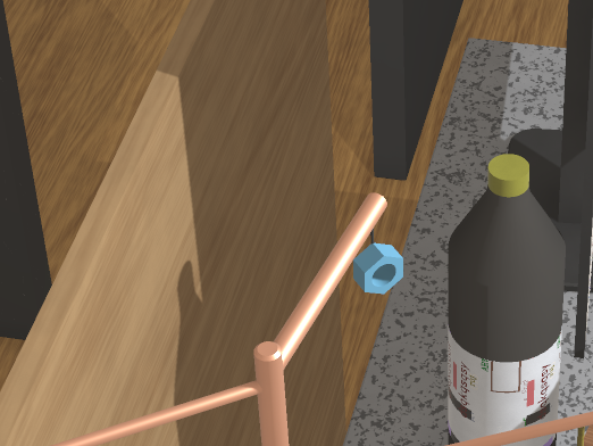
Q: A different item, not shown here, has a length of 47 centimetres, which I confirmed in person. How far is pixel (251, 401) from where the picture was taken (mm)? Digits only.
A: 2068
